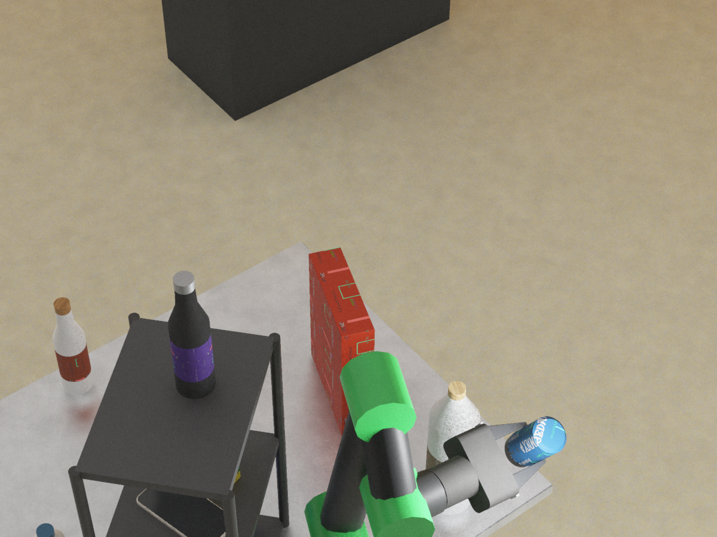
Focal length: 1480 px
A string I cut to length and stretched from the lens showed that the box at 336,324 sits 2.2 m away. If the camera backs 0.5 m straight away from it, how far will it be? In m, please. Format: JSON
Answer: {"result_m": 2.7}
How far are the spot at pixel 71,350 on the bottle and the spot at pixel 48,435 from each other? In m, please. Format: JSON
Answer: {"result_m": 0.14}
